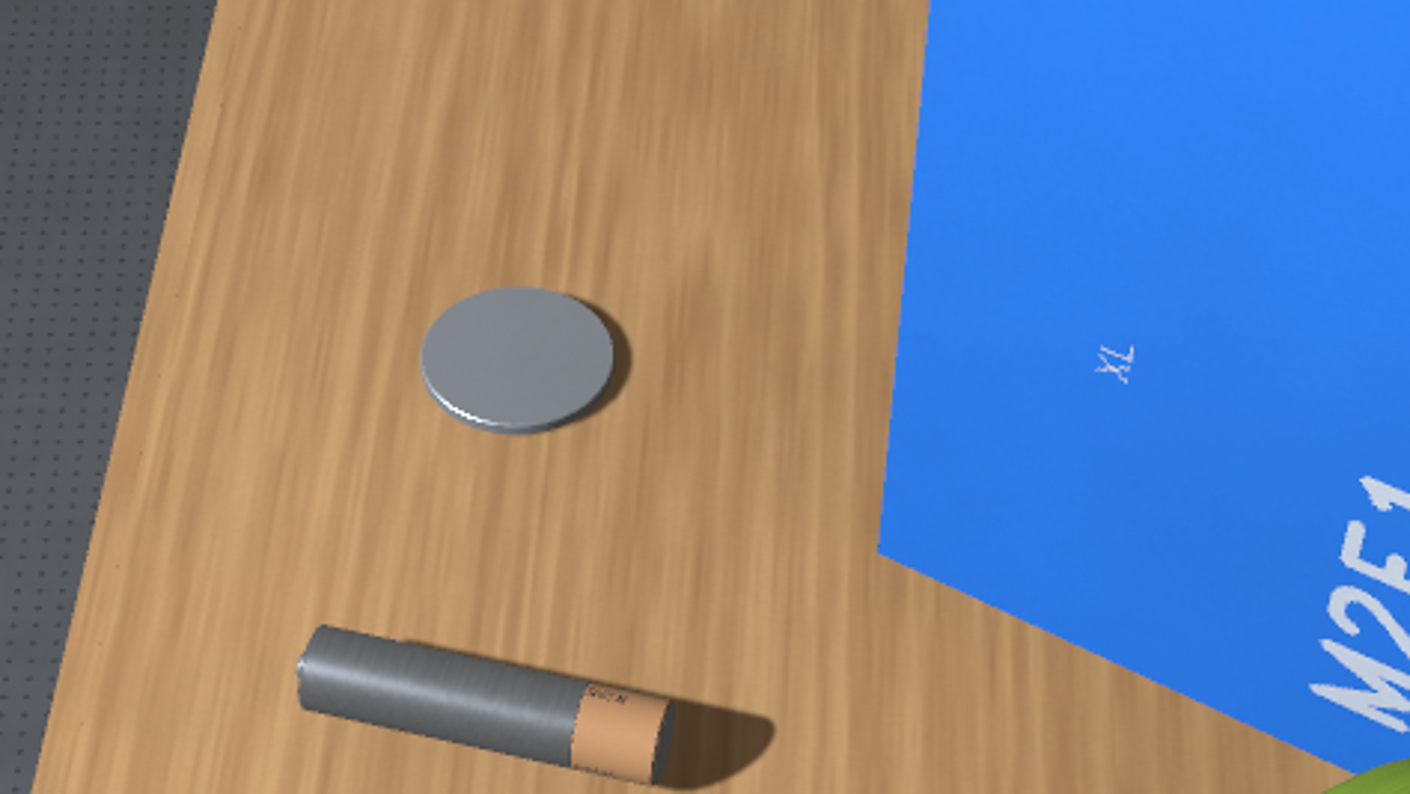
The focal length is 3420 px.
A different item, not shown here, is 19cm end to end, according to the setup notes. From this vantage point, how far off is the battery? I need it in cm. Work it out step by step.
True span ≈ 4.5 cm
Endpoints: (298, 664), (667, 744)
Span in pixels = √((667 − 298)² + (744 − 664)²) = 378 px
Depth = focal length × true span ÷ span in pixels = 3420 × 4.5 ÷ 378 = 40.7 cm
